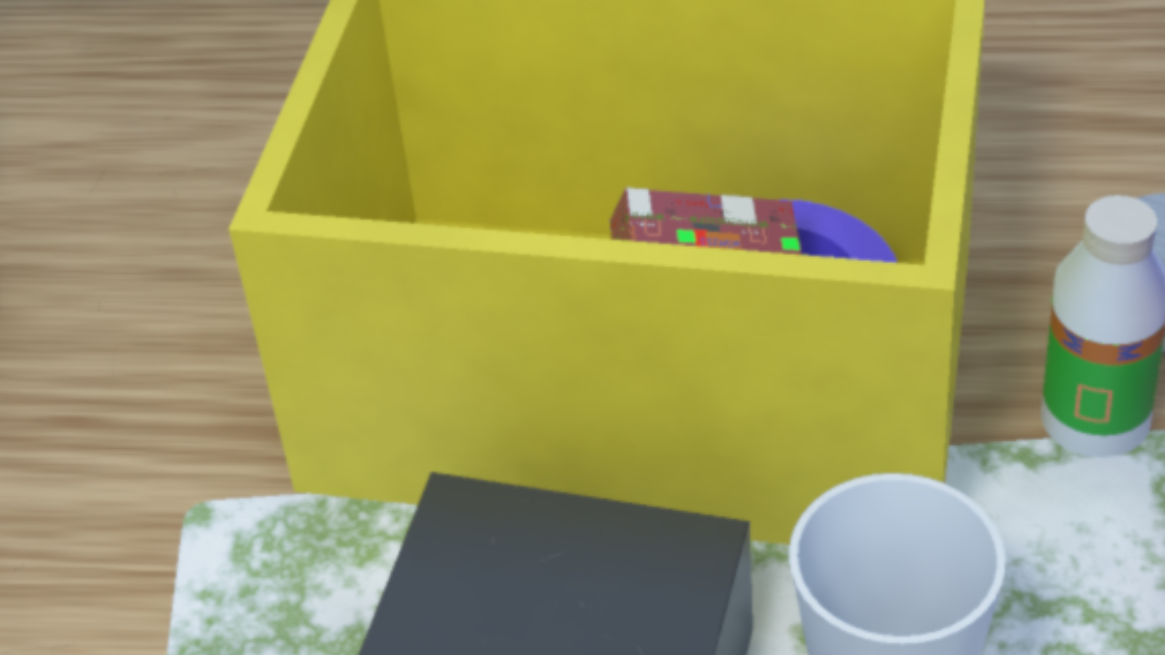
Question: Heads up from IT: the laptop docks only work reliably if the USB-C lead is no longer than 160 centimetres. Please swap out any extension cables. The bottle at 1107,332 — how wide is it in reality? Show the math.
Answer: Depth ≈ 97.8 cm
Edges: (1050, 320), (1163, 332)
Size in pixels = √((1163 - 1050)² + (332 - 320)²) = 114 px
Focal length ≈ 2220 px
Real size = depth · size in pixels / focal length = 97.8 · 114 / 2220 = 5.0 cm
